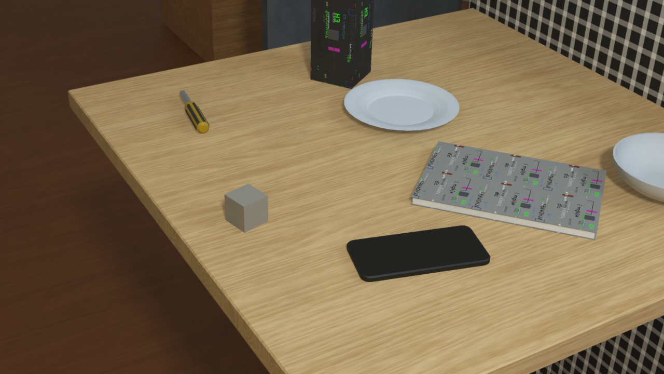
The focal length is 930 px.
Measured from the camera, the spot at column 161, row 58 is 3769 mm away.
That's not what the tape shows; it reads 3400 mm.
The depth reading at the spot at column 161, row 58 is 3400 mm.
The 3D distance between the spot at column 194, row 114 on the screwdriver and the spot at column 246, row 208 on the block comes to 251 mm.
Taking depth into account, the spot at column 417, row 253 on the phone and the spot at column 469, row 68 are 486 mm apart.
